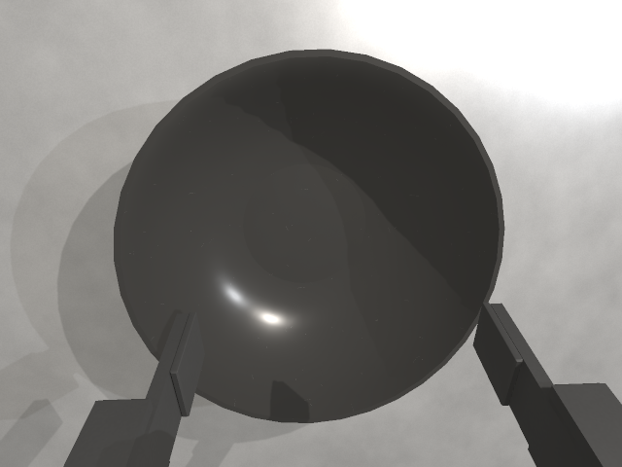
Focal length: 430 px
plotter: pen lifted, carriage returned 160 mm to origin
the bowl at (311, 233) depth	279 mm
